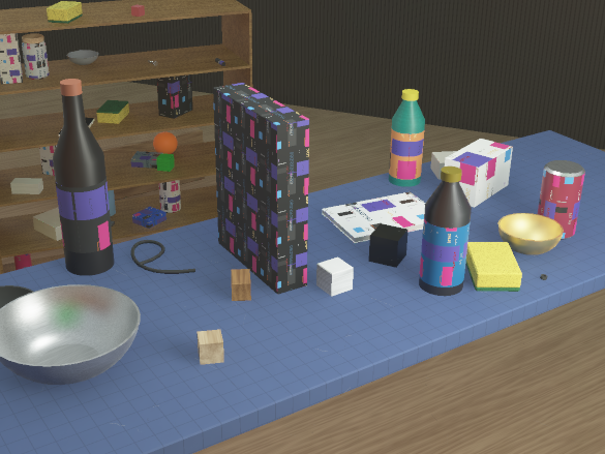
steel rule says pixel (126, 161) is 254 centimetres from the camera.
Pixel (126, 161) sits 254 centimetres from the camera.
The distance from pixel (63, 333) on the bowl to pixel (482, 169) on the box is 68.6 centimetres.
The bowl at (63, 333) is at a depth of 106.3 centimetres.
